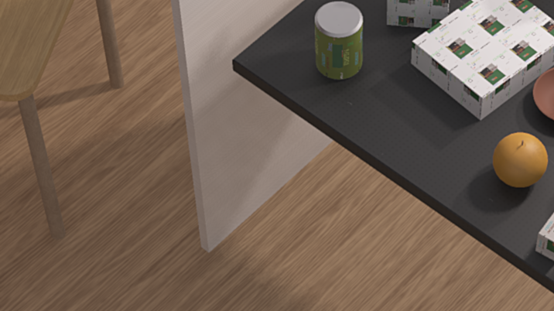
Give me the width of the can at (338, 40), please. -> 0.07 m.
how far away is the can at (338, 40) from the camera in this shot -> 2.66 m.
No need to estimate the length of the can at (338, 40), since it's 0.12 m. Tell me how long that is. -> 0.12 m.
